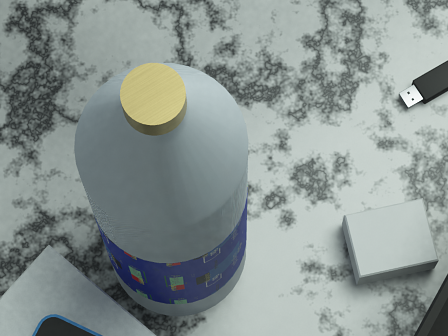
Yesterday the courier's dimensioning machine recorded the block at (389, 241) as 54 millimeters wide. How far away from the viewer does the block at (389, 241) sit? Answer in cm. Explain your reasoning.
Real size ≈ 5.4 cm (as stated)
Edges: (348, 250), (431, 232)
Apparent size = √((431 − 348)² + (250 − 232)²) = 85 px
Focal length ≈ 1530 px
Distance from the camera = focal length × real size ÷ apparent size = 1530 × 5.4 ÷ 85 = 97.2 cm
